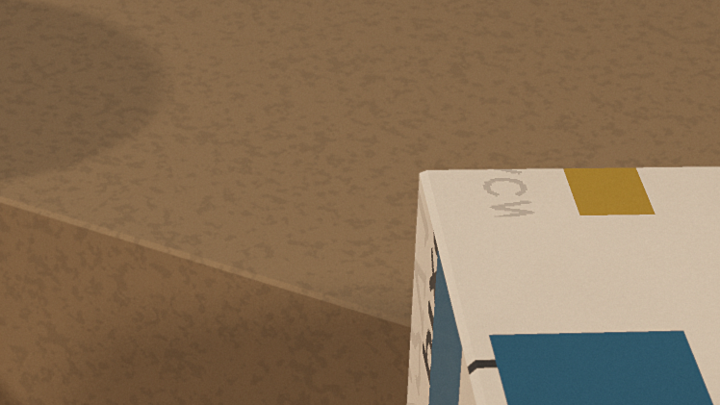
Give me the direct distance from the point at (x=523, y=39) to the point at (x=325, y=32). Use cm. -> 4.3
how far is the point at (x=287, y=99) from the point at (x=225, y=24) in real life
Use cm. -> 3.9
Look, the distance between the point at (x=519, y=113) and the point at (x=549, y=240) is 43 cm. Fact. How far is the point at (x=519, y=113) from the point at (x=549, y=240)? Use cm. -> 43
